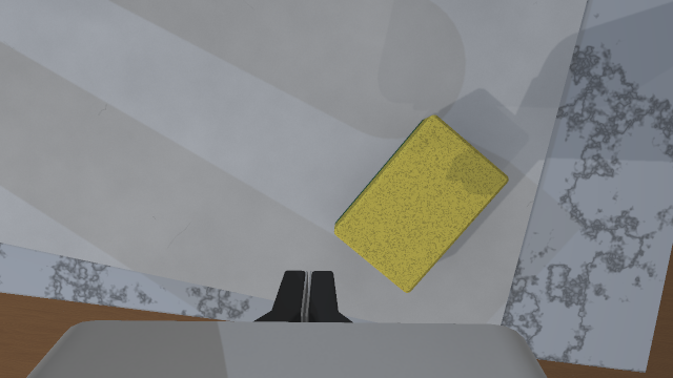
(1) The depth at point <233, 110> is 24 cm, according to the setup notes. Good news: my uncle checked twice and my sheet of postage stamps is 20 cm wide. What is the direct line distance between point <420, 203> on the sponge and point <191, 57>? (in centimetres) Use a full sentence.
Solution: From point <420, 203> on the sponge to point <191, 57> it is 17.6 centimeters.
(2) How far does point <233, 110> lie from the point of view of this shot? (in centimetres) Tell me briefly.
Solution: The z-distance from the camera to point <233, 110> is 24 centimeters.
